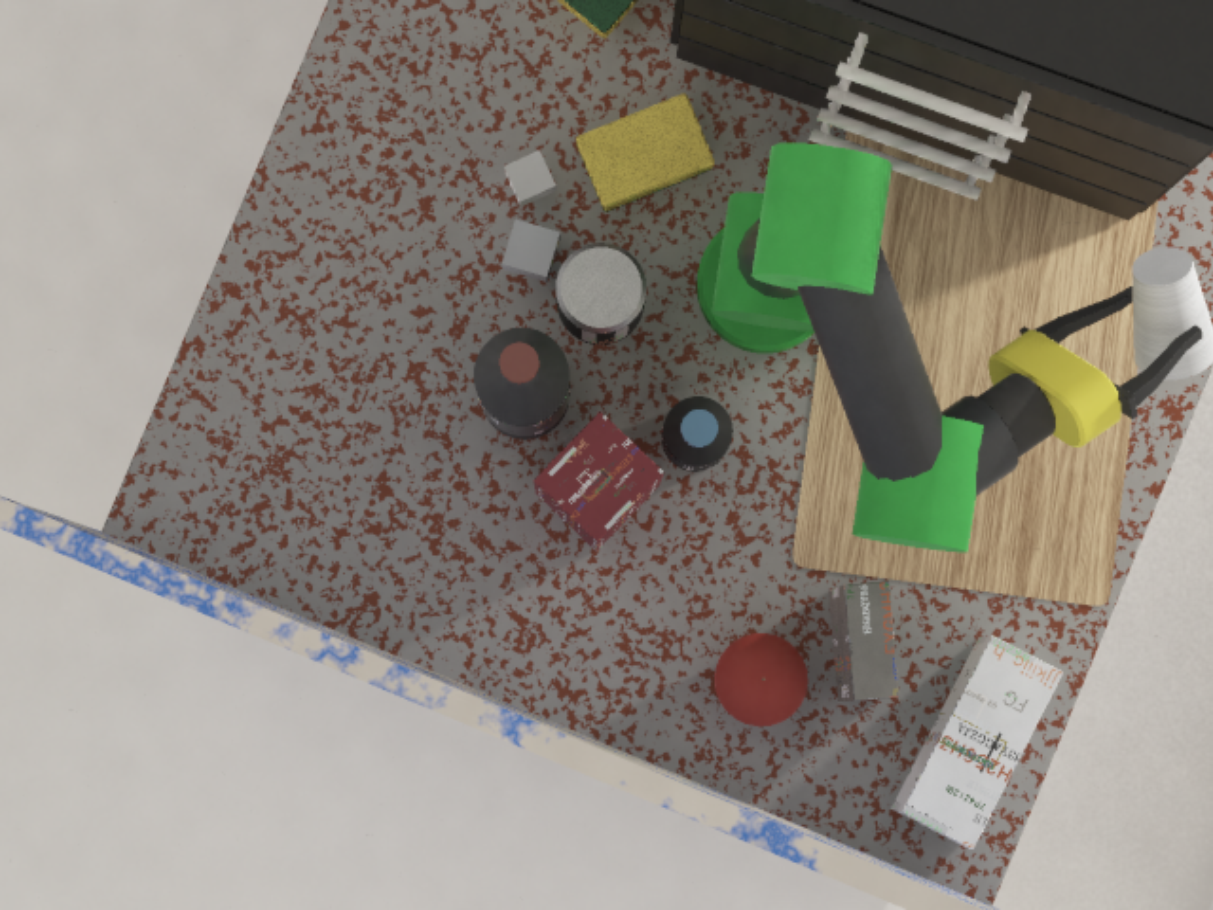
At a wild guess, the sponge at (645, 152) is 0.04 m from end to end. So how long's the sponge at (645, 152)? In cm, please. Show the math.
Depth ≈ 310.5 cm
Opposite edges: (590, 174), (699, 130)
Span in pixels = √((699 - 590)² + (174 - 130)²) = 118 px
Focal length ≈ 3710 px
Actual span = depth × span in pixels / focal length = 310.5 × 118 / 3710 = 9.9 cm
